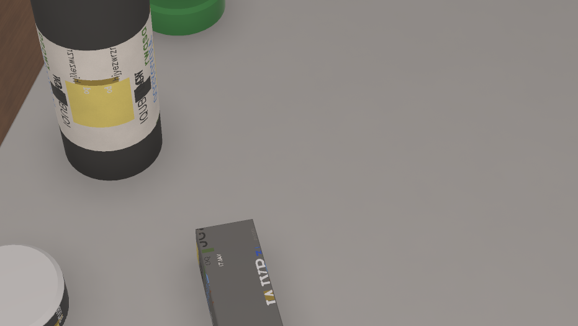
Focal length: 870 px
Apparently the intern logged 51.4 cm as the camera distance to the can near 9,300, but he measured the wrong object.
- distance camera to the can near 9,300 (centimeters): 63.1
